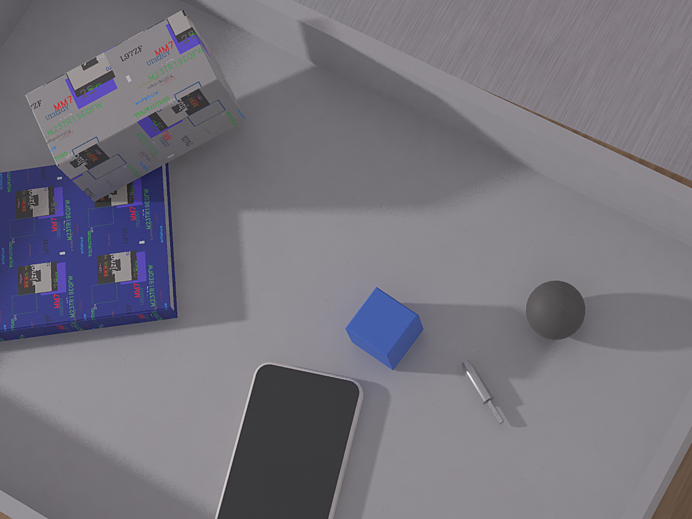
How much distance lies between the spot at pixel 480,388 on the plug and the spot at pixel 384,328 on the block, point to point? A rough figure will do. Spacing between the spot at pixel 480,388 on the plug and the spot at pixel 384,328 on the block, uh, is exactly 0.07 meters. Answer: 0.07 meters
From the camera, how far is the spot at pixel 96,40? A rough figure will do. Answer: 1.18 meters
